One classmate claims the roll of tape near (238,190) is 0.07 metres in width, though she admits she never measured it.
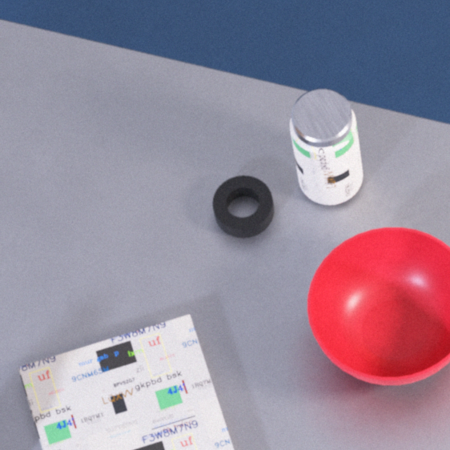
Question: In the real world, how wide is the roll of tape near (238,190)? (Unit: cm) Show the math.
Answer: Distance ~ 344.1 cm
Opposite edges: (214, 213), (272, 200)
Span in the image = sqrt((272 - 214)**2 + (213 - 200)**2) = 59 px
Focal length ~ 3590 px
Physical span = distance * span in the image / focal length = 344.1 * 59 / 3590 = 5.7 cm
